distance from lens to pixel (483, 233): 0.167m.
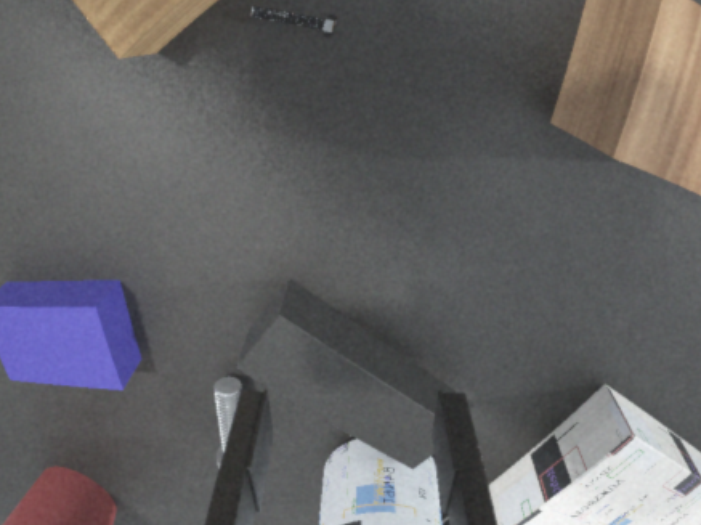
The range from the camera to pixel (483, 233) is 0.167m.
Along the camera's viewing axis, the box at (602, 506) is 0.186m out.
